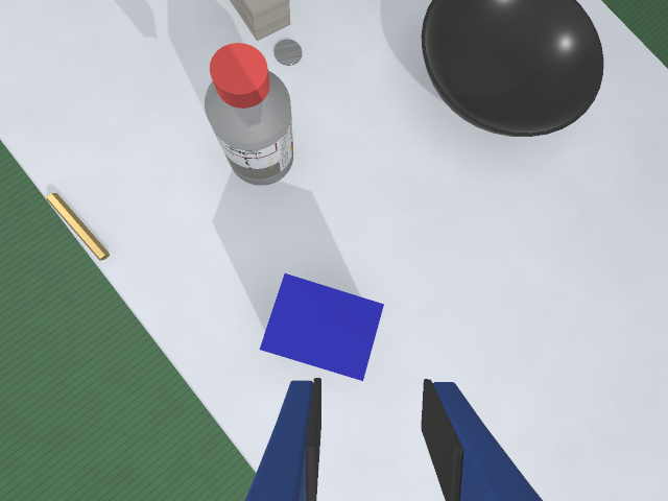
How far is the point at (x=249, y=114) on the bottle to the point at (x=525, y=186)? Looks like 23.7 centimetres.
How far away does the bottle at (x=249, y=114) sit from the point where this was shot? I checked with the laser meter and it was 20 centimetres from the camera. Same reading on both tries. That's 20 centimetres.
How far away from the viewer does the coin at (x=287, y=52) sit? The depth is 30.3 centimetres.
